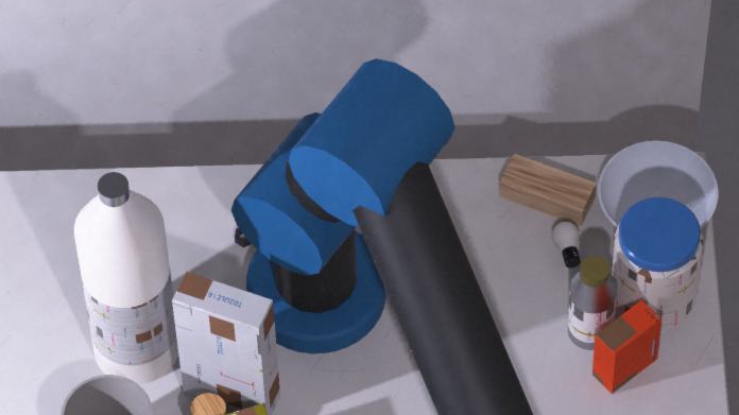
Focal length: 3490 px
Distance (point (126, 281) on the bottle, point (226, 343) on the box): 0.12 m.
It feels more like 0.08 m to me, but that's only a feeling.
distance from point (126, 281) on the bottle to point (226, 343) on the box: 0.12 m.
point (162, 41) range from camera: 3.76 m.
